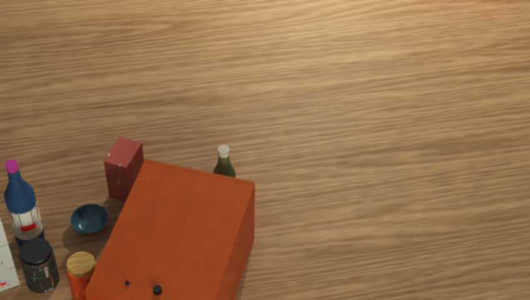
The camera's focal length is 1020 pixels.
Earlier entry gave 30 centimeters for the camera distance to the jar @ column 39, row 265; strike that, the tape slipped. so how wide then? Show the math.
Depth ≈ 254.1 cm
Edges: (22, 269), (56, 261)
Apparent size = √((56 - 22)² + (269 - 261)²) = 35 px
Actual size = depth · apparent size / focal length = 254.1 · 35 / 1020 = 8.7 cm
